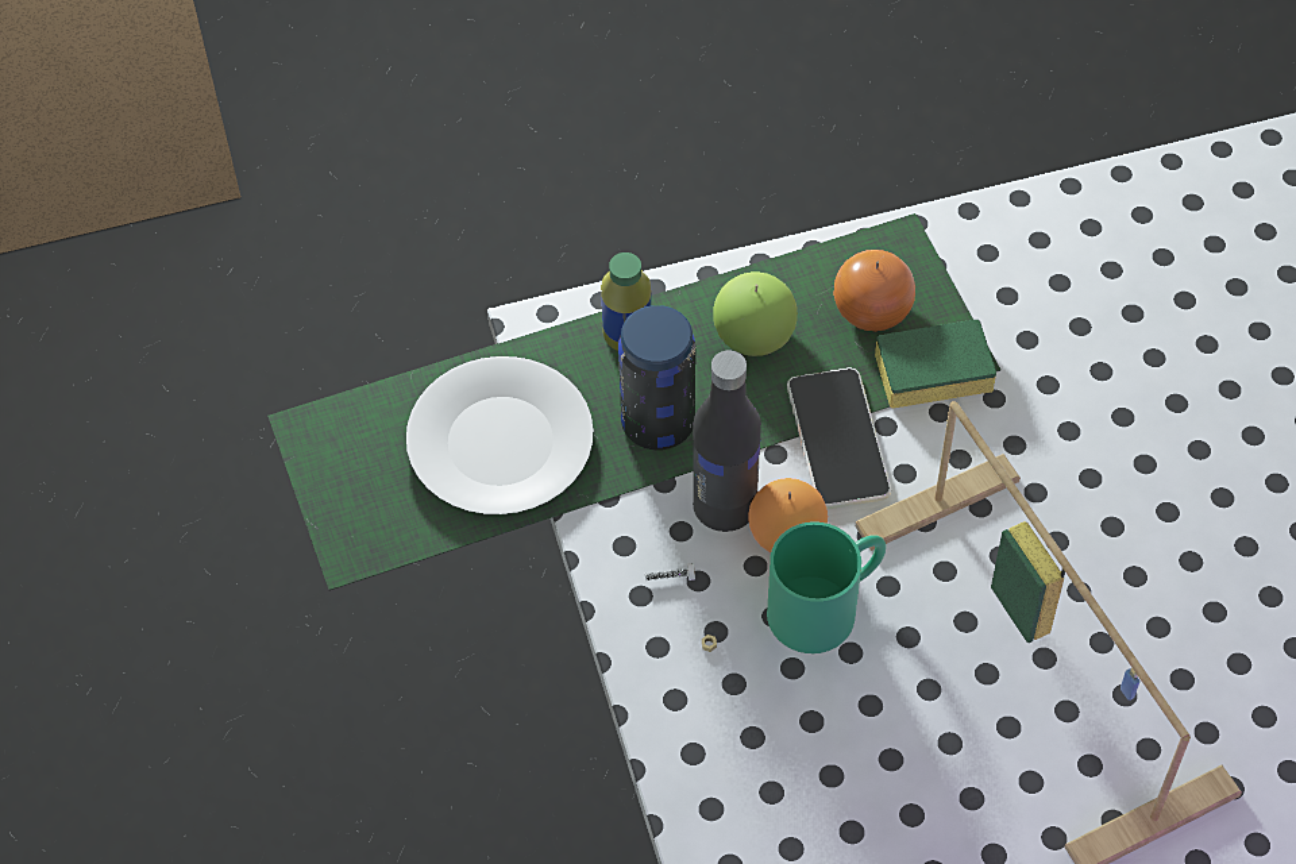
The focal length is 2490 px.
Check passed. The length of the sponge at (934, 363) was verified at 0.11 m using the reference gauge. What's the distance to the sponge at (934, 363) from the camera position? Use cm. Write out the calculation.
Actual span ≈ 11.0 cm (given)
Opposite edges: (881, 372), (990, 354)
Apparent span = √((990 - 881)² + (372 - 354)²) = 110 px
Depth = focal length × actual span / apparent span = 2490 × 11.0 / 110 = 249.0 cm
